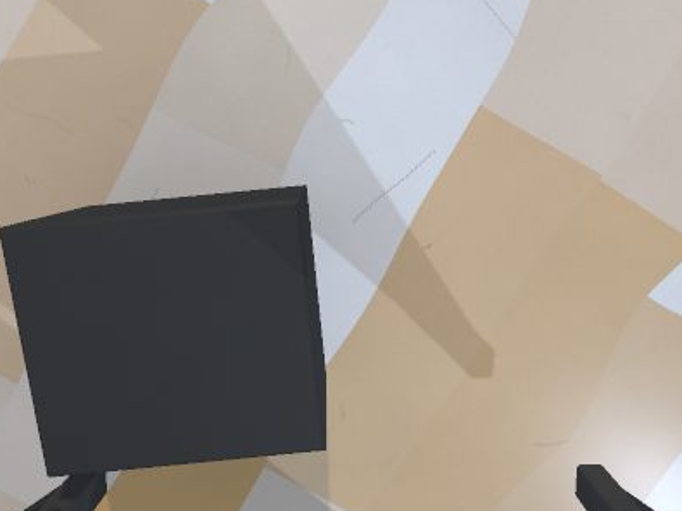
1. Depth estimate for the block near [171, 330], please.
about 0.097 m
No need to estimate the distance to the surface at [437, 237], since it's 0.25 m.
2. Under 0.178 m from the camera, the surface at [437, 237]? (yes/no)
no
